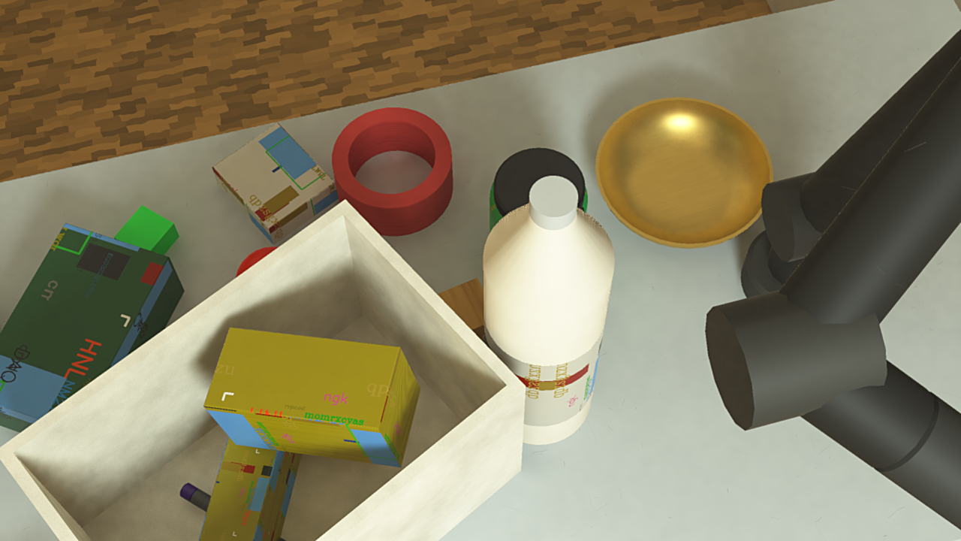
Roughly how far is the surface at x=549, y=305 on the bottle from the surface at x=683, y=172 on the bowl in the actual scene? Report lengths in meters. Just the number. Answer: 0.372
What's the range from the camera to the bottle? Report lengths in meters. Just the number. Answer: 0.848
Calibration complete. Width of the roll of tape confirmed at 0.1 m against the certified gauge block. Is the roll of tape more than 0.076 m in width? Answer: Yes.
